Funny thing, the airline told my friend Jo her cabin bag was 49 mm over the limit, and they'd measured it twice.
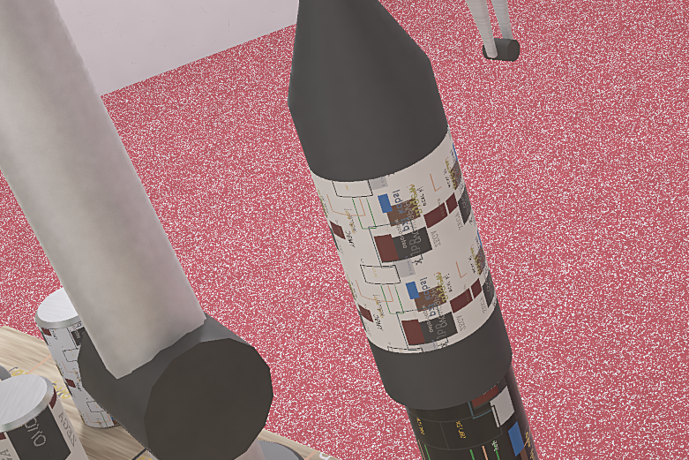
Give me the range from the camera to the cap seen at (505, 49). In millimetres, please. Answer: 1220
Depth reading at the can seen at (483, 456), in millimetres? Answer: 877
